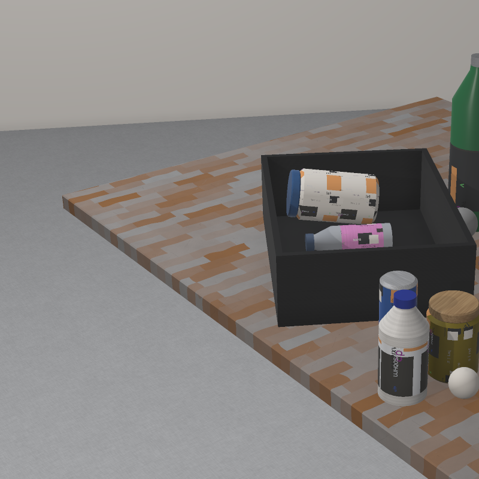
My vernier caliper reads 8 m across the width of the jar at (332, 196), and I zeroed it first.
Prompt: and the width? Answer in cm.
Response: I think there's been a mix-up: it looks like 8 centimeters, not 8 m.

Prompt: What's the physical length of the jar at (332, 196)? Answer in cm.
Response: 15 centimeters.

